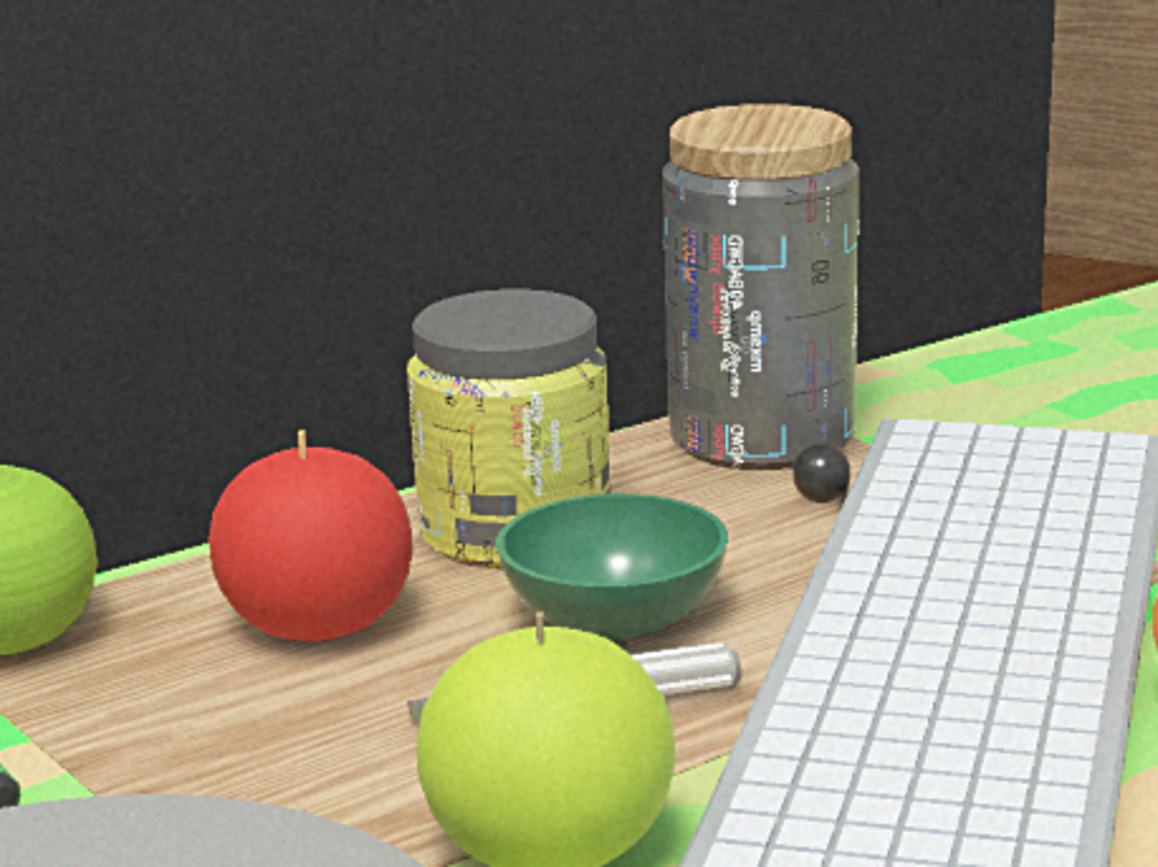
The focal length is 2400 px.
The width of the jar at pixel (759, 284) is 83 millimeters.
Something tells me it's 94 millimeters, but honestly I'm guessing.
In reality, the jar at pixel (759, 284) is 83 millimeters wide.
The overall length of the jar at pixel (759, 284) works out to 161 millimeters.
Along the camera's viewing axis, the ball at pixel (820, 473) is 1024 millimeters out.
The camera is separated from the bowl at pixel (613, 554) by 965 millimeters.
